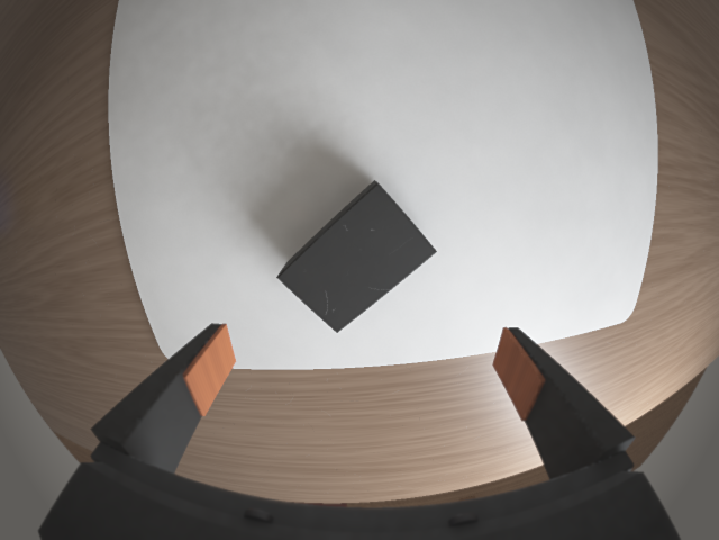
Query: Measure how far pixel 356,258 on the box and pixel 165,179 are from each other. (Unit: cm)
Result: 12.5 centimetres
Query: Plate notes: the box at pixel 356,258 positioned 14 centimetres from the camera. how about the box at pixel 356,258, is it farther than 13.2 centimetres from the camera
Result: Yes
